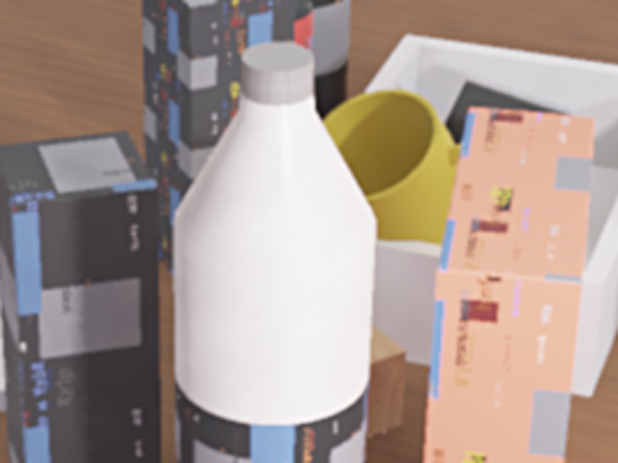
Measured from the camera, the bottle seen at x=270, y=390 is 0.91 m away.
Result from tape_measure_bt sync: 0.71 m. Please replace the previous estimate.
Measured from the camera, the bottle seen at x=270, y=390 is 0.71 m away.
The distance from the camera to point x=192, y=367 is 0.72 m.
